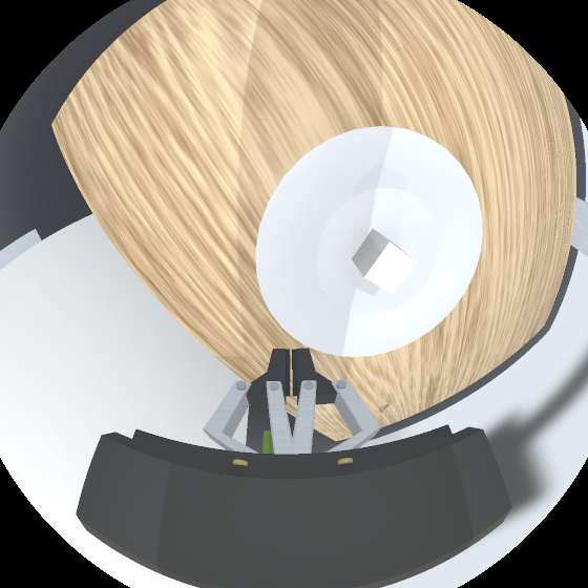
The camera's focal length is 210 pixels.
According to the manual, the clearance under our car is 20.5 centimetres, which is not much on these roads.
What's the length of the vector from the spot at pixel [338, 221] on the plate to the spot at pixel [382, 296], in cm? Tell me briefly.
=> Straight line: 8.4 centimetres.
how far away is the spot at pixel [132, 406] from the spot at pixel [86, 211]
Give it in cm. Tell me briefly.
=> 141.8 centimetres
